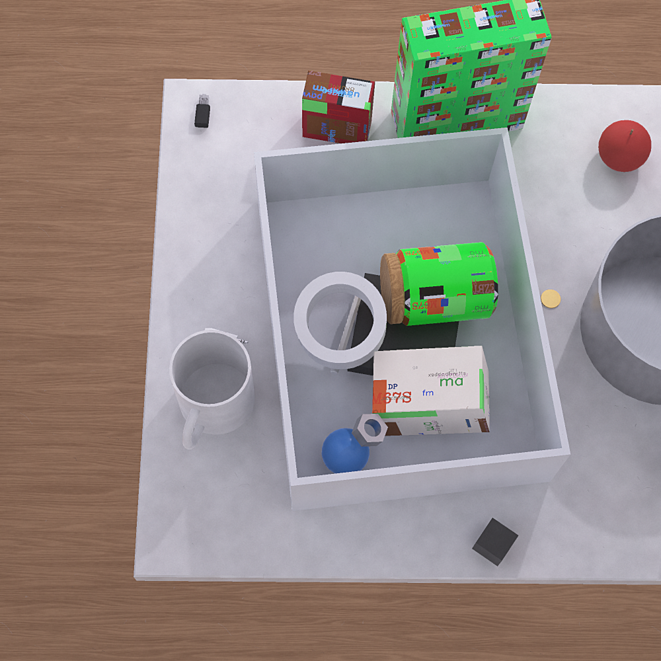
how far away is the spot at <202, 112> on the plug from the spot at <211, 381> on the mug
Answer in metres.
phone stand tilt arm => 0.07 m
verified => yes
Roughly 0.36 metres.
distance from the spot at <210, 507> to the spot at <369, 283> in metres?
Roughly 0.31 metres.
